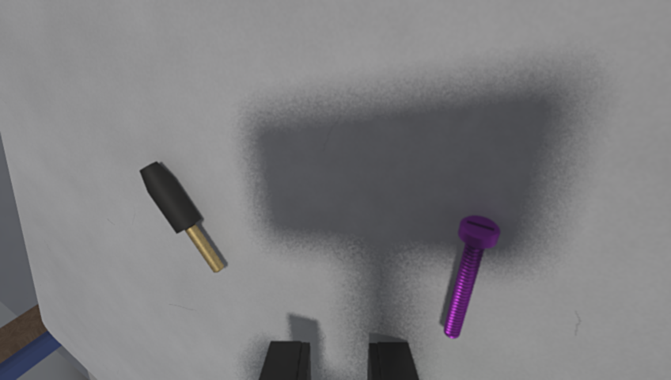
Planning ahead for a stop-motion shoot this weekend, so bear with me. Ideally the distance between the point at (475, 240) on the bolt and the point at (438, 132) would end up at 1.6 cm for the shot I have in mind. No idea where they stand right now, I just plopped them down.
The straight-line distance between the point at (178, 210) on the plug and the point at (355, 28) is 8 cm.
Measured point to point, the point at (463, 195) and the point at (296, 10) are 5 cm apart.
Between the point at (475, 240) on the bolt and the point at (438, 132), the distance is 2.2 cm.
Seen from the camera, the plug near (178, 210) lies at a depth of 12.1 cm.
